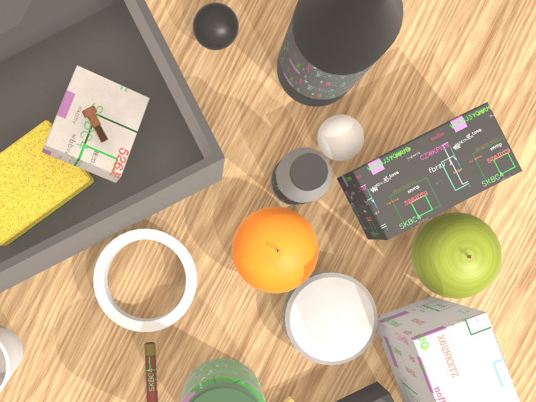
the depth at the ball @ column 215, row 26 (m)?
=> Roughly 0.709 m from the viewpoint.
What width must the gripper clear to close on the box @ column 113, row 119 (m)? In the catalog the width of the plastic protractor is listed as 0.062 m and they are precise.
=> My estimate is 0.071 m.
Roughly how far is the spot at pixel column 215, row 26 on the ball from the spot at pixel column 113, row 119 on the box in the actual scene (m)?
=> 0.124 m or so.
